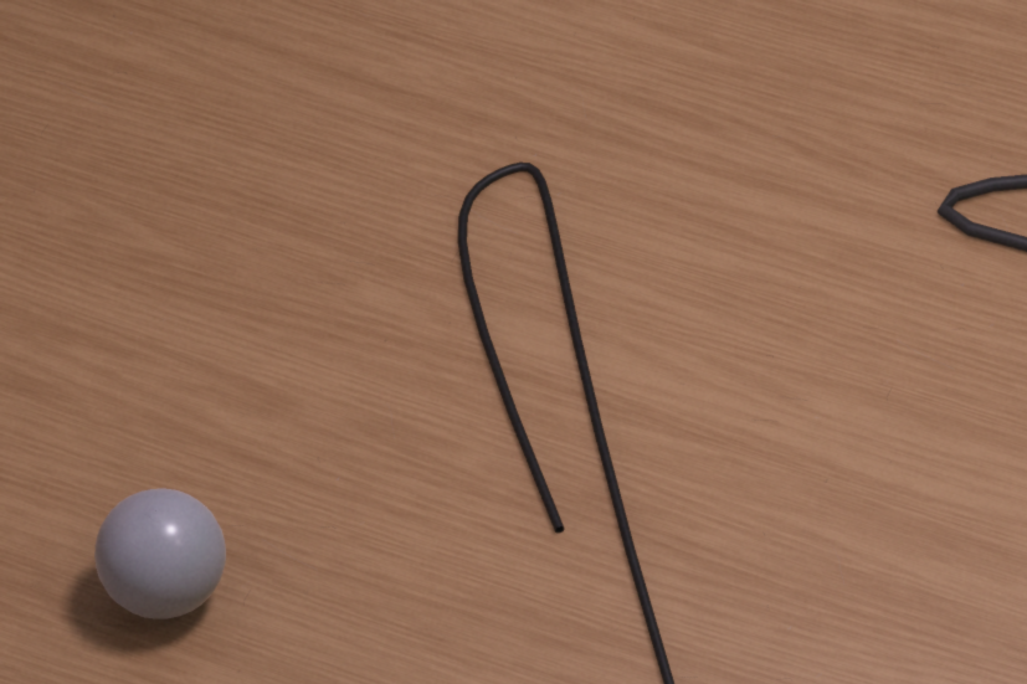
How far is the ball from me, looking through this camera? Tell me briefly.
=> The camera is 1.3 metres from the ball.
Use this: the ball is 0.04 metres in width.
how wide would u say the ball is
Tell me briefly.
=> According to the information above, 0.04 metres.
